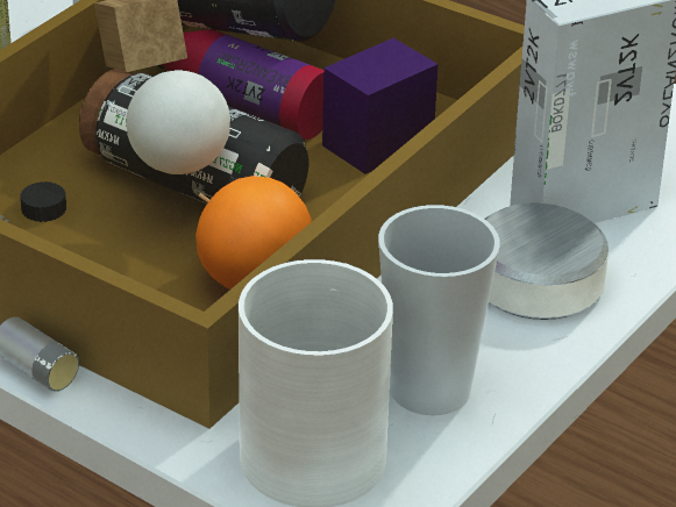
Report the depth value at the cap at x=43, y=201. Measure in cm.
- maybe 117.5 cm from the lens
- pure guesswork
Approximately 135.5 cm.
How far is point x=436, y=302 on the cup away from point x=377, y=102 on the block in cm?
Approximately 26.4 cm.
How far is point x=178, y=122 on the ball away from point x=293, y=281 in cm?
Approximately 17.1 cm.
